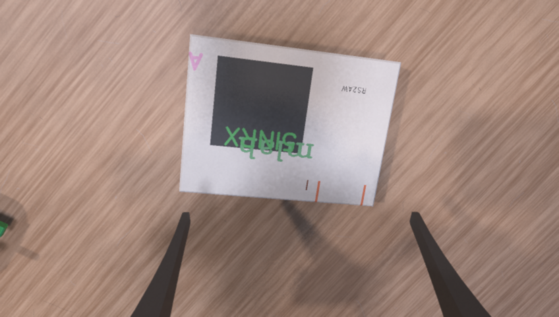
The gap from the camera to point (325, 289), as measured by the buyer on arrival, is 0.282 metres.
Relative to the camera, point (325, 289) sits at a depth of 0.282 metres.
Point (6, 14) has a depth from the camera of 0.215 metres.
